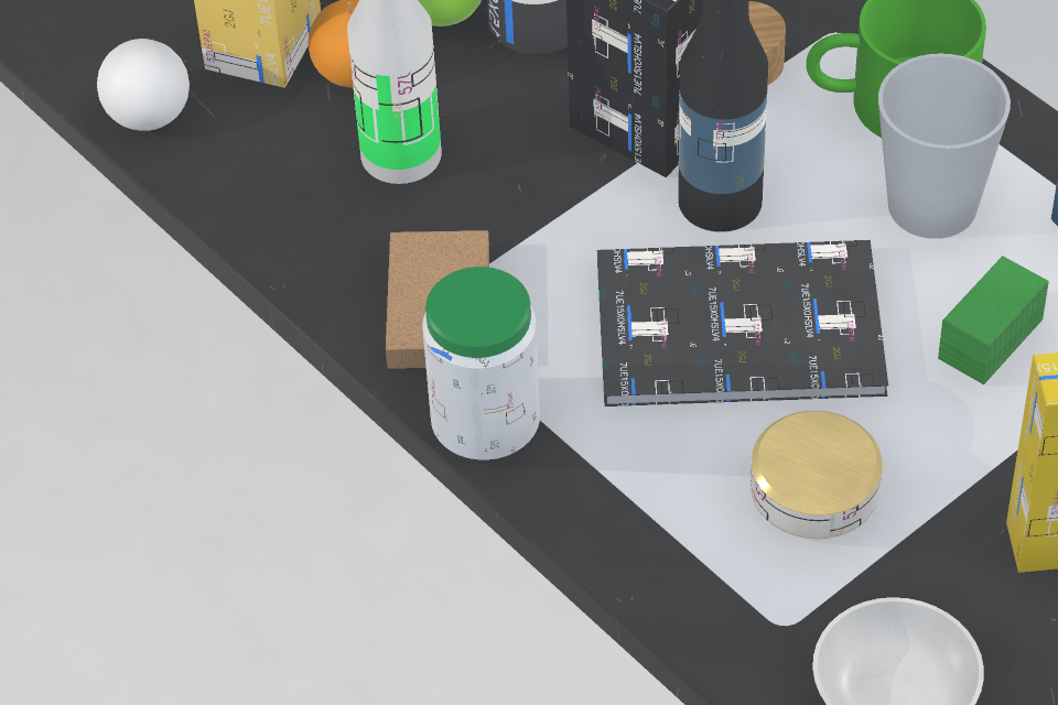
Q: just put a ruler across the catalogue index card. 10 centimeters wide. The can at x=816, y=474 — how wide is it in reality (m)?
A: 0.08
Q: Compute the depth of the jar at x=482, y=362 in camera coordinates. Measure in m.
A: 1.92
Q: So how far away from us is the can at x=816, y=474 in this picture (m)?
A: 1.95
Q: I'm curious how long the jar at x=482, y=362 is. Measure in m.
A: 0.13
